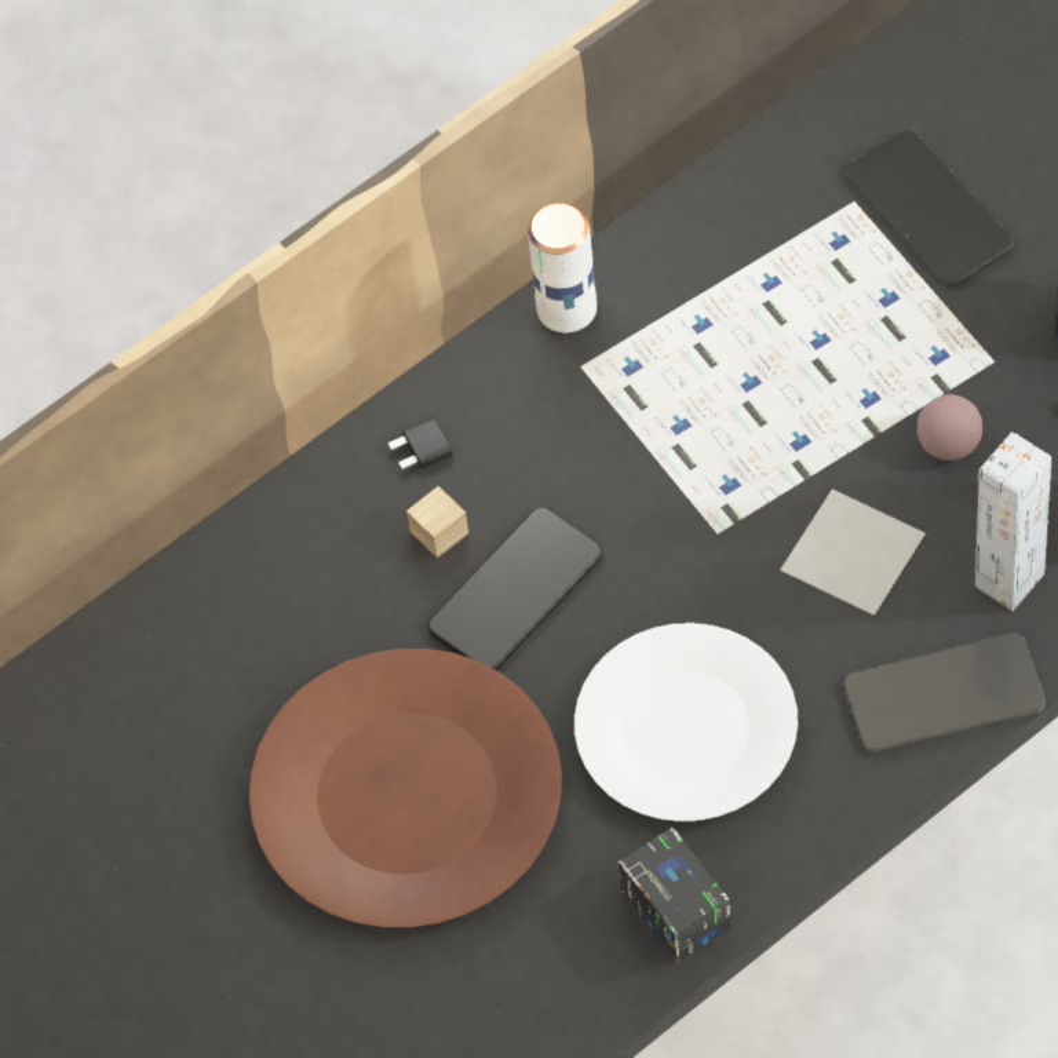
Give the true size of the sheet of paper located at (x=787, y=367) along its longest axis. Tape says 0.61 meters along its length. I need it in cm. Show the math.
Real size ≈ 61.0 cm (given)
No estimate is needed, so the answer is 61.0 cm.
